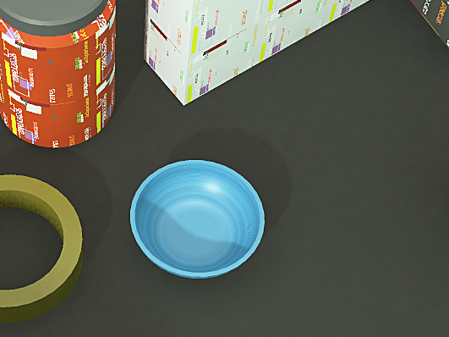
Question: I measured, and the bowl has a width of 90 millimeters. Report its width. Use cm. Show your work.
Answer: Real size ≈ 9.0 cm (given)
So the width is 9.0 cm.
